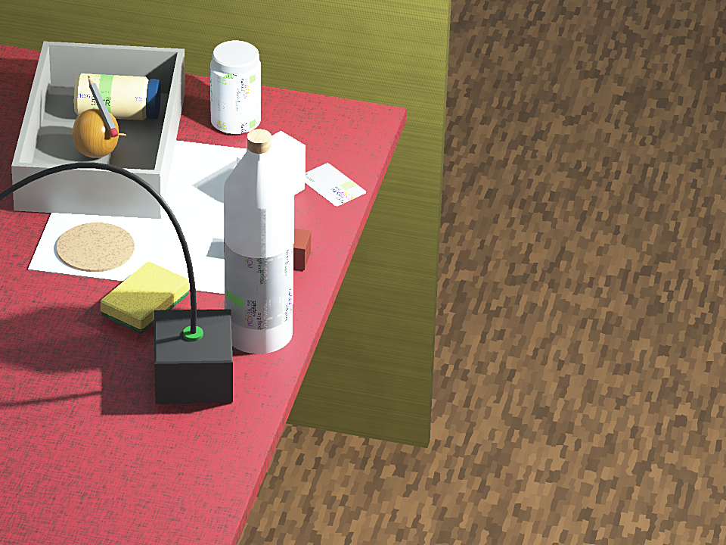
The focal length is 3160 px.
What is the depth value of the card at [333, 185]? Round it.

14 ft.

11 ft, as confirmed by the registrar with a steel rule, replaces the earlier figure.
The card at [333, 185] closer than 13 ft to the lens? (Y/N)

Y.

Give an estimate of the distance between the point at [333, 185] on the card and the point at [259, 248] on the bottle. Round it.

1 ft.

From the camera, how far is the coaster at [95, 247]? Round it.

11 ft.

